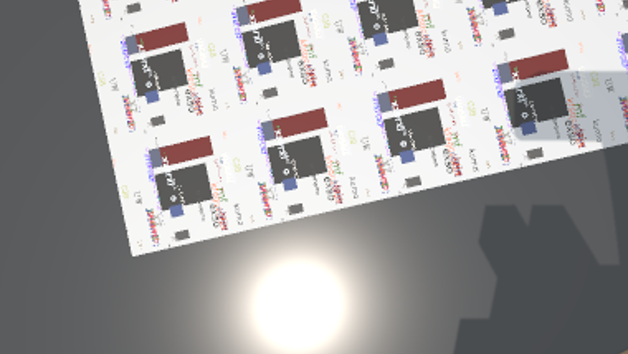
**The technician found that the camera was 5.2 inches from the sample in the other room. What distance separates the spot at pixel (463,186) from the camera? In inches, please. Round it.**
12

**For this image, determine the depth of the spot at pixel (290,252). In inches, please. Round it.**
12

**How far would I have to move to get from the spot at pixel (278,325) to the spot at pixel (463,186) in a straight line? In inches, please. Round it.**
4

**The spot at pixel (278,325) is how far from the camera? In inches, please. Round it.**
12

